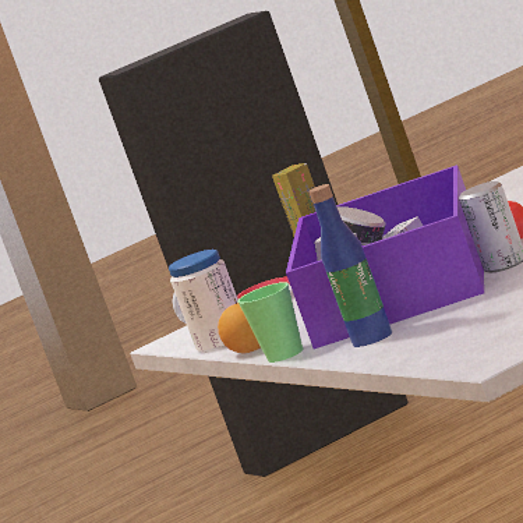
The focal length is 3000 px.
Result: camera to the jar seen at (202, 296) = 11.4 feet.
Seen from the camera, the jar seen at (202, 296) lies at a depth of 11.4 feet.
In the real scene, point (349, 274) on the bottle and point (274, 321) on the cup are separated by 0.4 feet, point to point.
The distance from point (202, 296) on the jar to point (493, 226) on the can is 1.2 feet.
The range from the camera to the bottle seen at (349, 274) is 10.6 feet.
